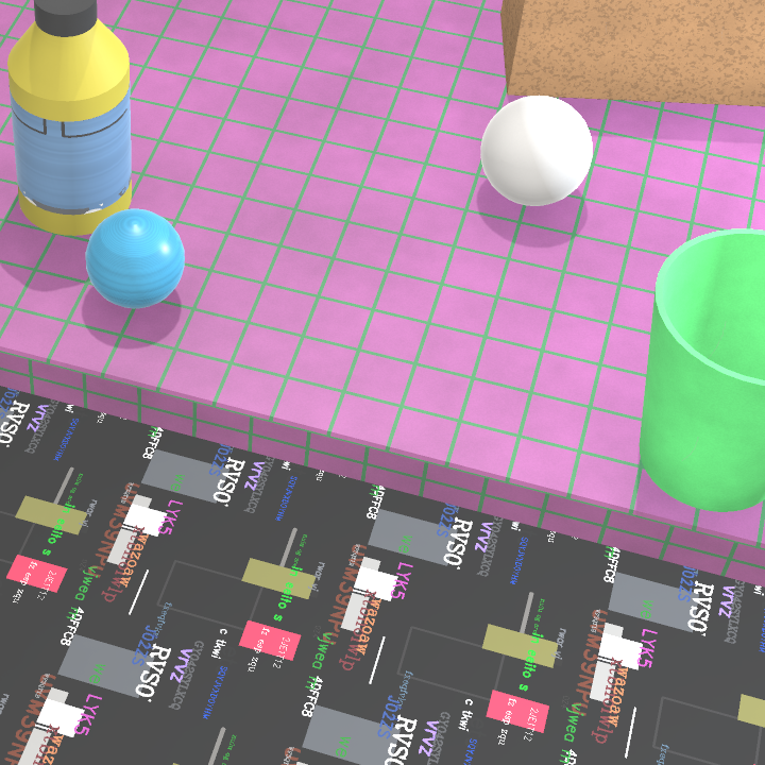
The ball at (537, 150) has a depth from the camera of 89.7 centimeters.
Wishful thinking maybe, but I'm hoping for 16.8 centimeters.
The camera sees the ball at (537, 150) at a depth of 89.7 centimeters.
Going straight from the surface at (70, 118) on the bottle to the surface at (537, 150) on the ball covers 23.5 centimeters.
